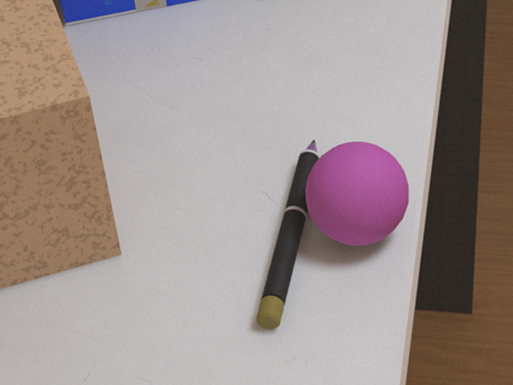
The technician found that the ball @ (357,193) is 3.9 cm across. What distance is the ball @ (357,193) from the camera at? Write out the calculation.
Real size = 3.9 cm (as stated)
Edge pixels: (305, 193), (408, 193)
Size in the image = 408 - 305 = 103 px
Focal length ≈ 1320 px
Depth = focal length × real size / size in the image = 1320 × 3.9 / 103 = 50.0 cm
